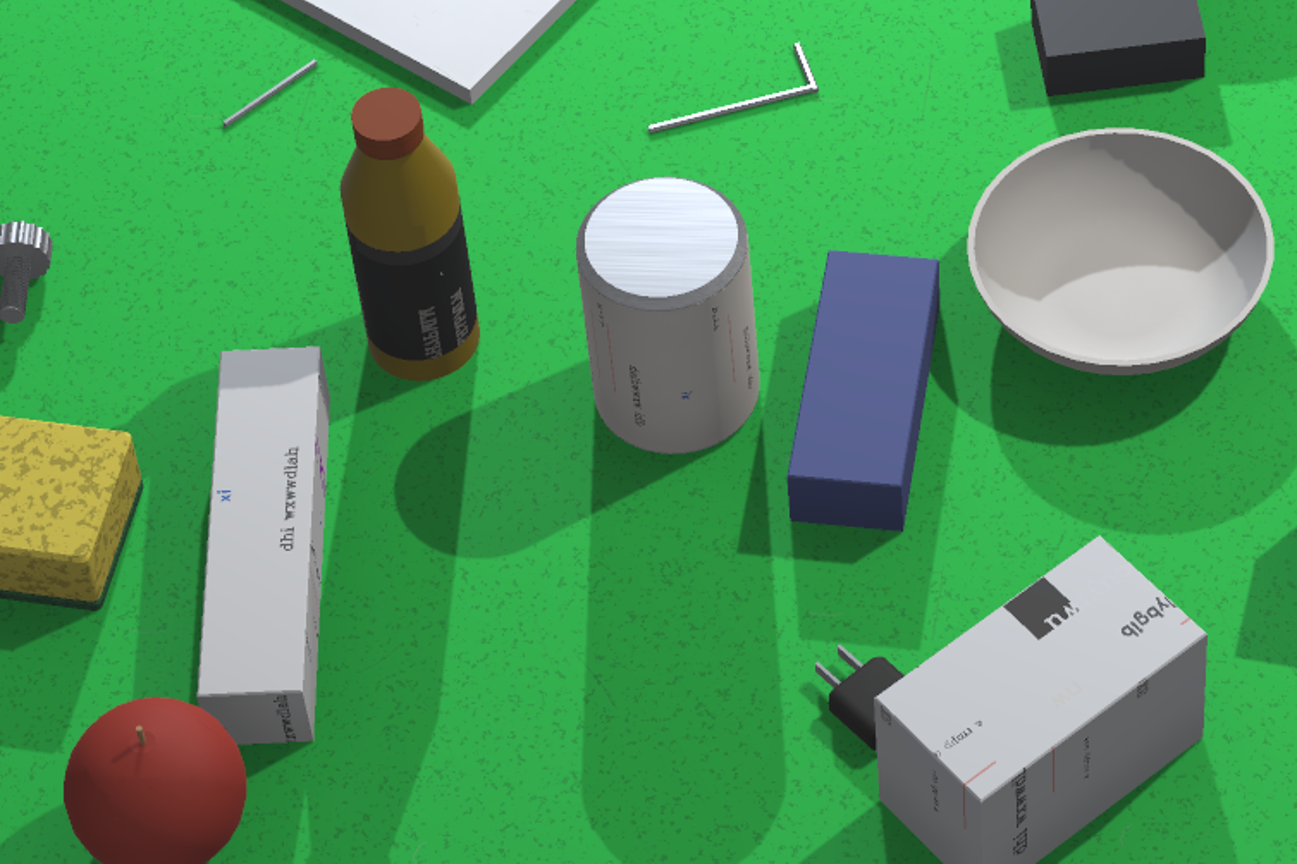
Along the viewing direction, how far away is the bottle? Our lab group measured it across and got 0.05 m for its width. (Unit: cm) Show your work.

Real size = 5.0 cm (from the question)
Edges: (350, 243), (464, 224)
Apparent size = √((464 - 350)² + (243 - 224)²) = 116 px
Focal length ≈ 4680 px
Depth = focal length · real size / apparent size = 4680 · 5.0 / 116 = 201.7 cm
